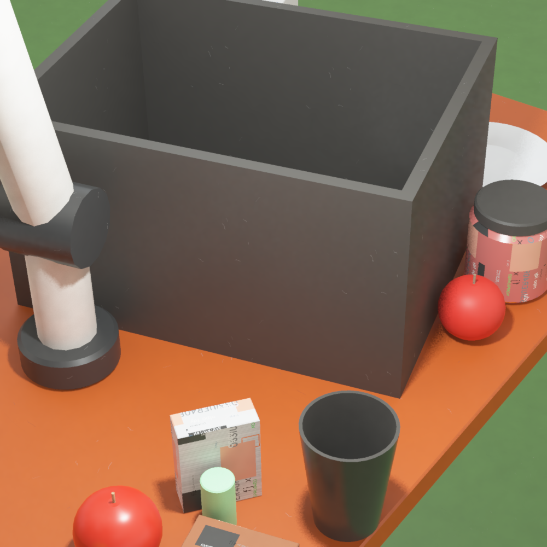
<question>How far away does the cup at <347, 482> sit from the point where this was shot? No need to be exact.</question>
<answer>Around 1.01 m</answer>
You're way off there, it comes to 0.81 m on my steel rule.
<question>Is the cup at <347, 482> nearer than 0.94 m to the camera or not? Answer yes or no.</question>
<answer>Yes</answer>
